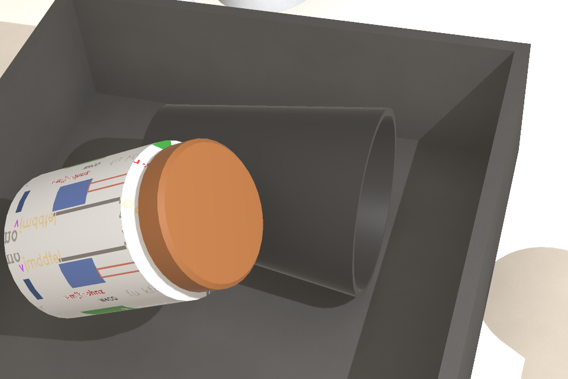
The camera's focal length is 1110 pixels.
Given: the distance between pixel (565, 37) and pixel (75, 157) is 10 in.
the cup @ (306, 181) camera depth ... 16.2 in
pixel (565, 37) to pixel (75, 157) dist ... 10 in
